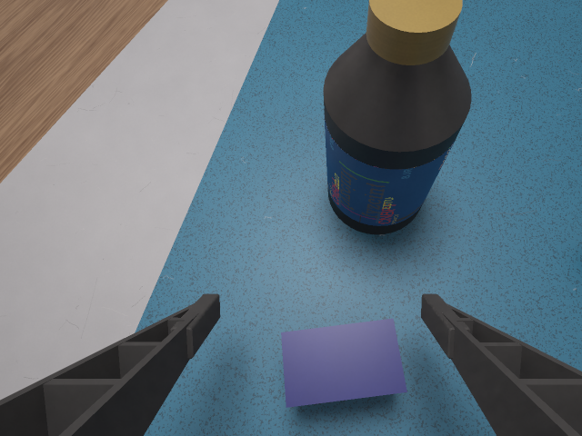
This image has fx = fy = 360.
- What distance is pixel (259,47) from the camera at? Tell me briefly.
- The camera is separated from pixel (259,47) by 30 centimetres.
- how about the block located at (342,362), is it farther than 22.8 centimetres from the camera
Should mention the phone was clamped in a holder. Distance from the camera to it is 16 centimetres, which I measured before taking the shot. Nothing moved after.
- no
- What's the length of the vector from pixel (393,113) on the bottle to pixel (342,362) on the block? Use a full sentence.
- A string stretched from pixel (393,113) on the bottle to pixel (342,362) on the block would measure 10.8 centimetres.
